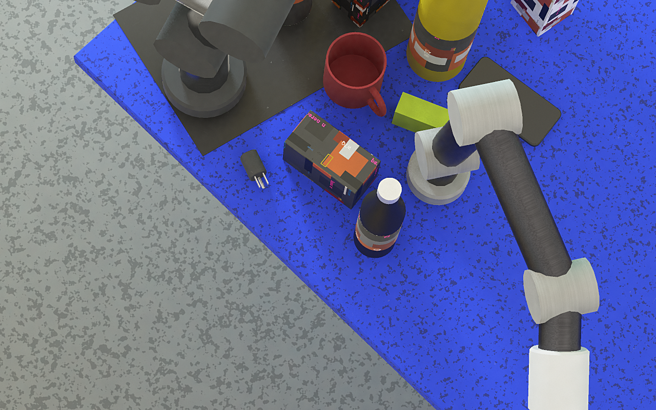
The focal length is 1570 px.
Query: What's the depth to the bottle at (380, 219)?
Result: approximately 2.1 m
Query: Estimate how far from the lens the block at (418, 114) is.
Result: approximately 2.2 m
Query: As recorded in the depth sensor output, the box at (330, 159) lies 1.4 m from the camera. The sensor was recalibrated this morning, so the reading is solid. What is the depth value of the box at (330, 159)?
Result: 1.4 m
